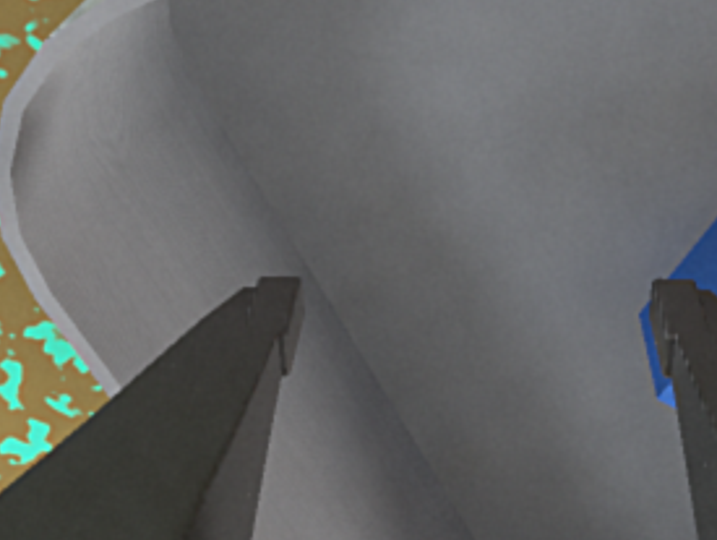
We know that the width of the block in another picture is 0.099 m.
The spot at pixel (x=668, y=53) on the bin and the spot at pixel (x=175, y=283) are 0.111 m apart.
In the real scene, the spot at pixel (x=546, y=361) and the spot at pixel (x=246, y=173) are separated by 0.085 m, point to point.
